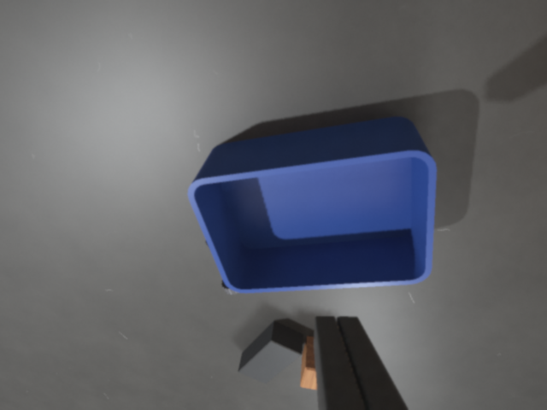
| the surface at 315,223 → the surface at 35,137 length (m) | 0.197 |
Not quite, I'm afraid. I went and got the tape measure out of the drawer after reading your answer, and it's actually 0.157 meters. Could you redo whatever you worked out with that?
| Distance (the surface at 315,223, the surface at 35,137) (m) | 0.157 |
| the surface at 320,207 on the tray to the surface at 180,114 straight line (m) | 0.085 |
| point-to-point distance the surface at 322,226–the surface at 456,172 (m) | 0.071 |
